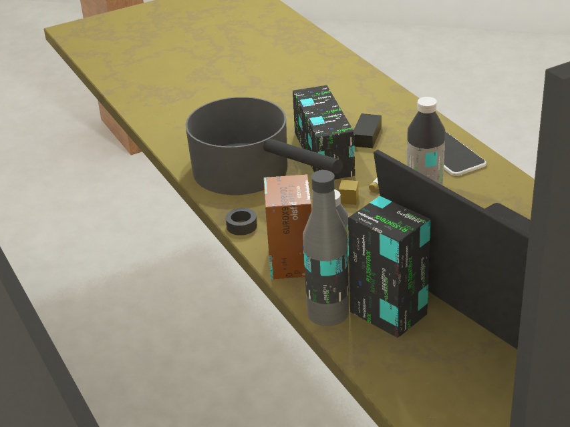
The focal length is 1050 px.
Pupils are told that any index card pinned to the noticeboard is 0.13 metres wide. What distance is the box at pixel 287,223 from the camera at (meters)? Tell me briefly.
Seen from the camera, the box at pixel 287,223 lies at a depth of 1.5 metres.
